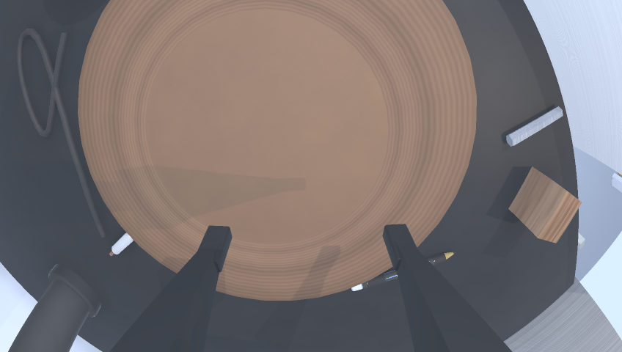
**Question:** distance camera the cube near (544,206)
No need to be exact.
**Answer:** Roughly 14 cm.

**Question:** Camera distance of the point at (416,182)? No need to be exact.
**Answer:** It's about 15 cm away.

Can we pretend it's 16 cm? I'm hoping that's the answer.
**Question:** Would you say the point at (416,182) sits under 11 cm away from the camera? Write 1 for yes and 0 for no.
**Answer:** 0

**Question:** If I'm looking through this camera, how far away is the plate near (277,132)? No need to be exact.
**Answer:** That's 14 cm.

